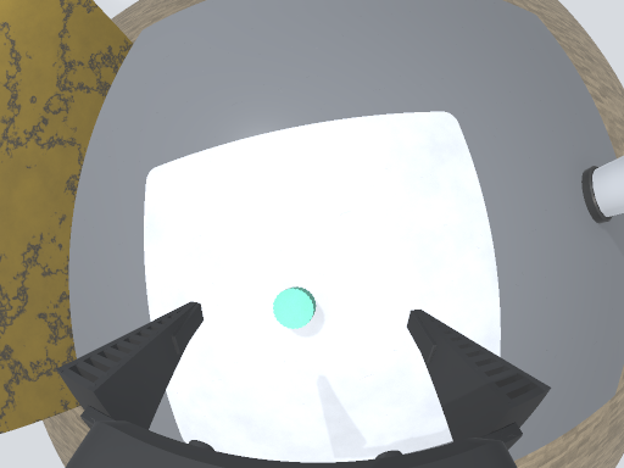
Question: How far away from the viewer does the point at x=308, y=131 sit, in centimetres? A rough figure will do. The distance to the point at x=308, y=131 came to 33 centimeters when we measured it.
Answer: 33

